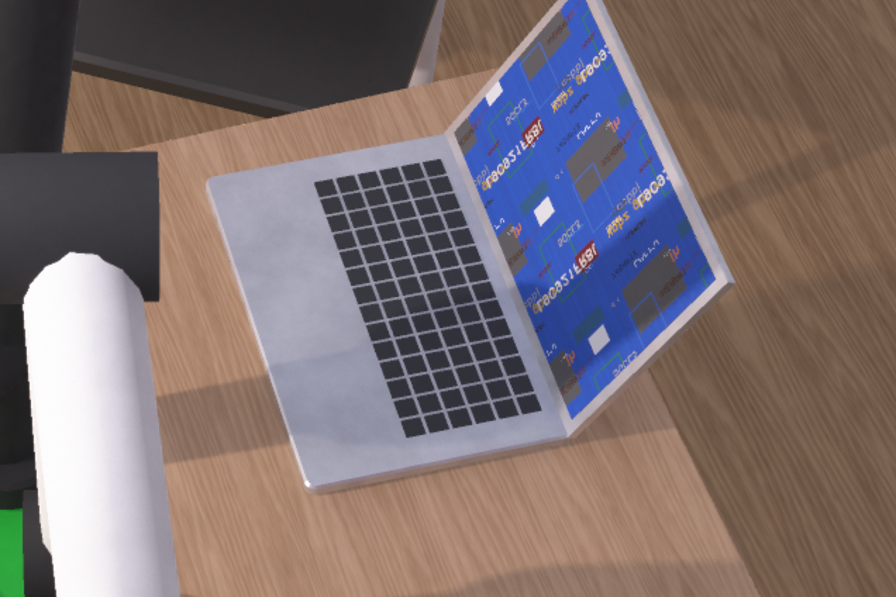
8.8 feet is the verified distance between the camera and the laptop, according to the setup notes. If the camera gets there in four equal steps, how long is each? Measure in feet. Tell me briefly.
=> It works out to 2.2 feet.
